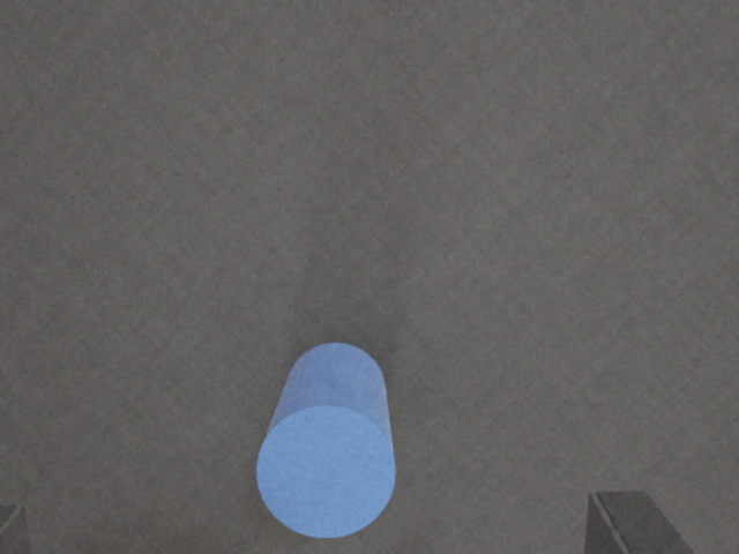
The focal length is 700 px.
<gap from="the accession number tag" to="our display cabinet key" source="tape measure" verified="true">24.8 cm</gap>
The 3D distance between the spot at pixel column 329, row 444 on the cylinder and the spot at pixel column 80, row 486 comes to 12.2 cm.
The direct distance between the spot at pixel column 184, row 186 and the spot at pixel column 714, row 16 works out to 18.3 cm.
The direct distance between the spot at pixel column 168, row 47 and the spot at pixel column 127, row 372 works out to 11 cm.
